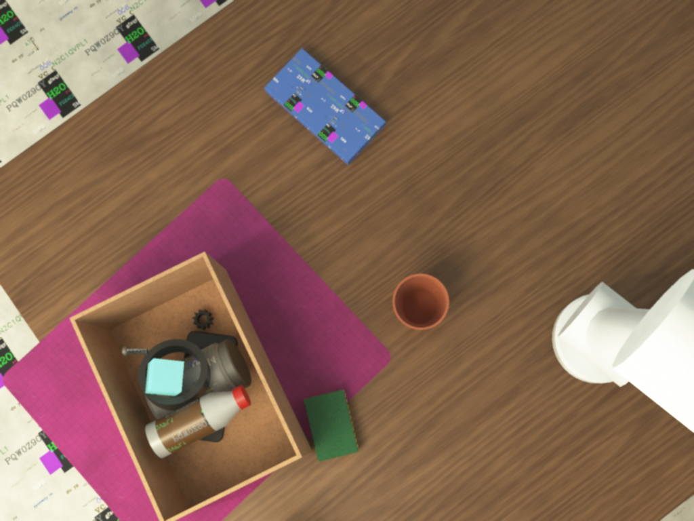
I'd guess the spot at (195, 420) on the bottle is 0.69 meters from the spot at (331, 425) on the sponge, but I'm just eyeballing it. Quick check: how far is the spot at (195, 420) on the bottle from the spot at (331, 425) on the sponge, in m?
About 0.21 meters apart.
